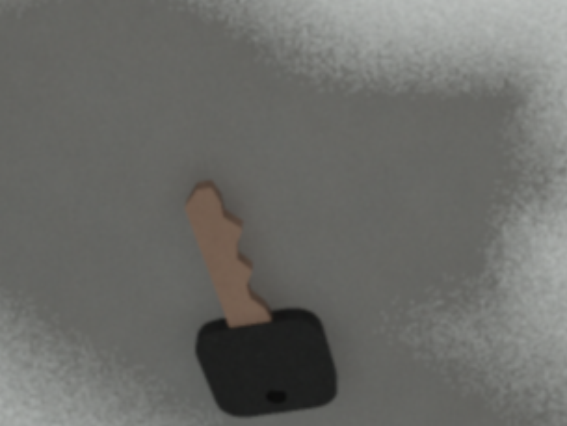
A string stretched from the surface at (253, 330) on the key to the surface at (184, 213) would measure 26 mm.
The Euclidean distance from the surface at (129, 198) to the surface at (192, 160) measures 13 mm.
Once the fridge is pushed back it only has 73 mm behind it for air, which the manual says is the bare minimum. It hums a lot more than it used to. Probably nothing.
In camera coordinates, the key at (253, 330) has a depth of 172 mm.
